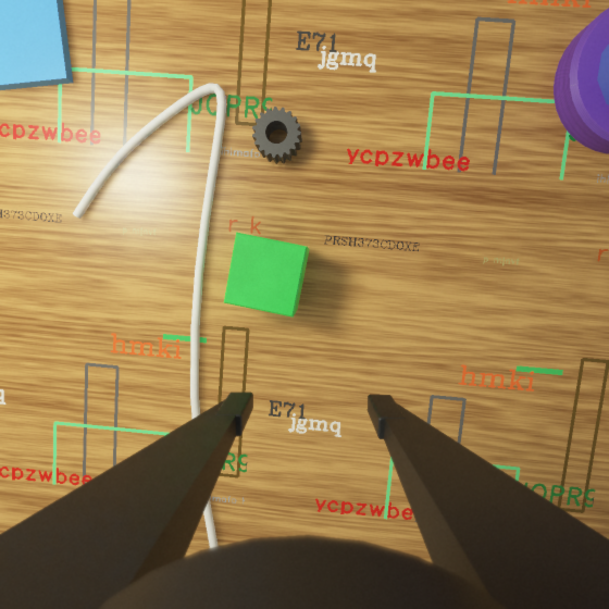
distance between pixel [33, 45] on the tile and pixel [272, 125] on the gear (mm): 172
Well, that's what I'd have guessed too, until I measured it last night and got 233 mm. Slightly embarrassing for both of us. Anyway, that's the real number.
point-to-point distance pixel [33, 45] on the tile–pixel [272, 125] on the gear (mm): 233
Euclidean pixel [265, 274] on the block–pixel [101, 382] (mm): 219
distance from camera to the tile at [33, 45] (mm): 361
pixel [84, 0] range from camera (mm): 365
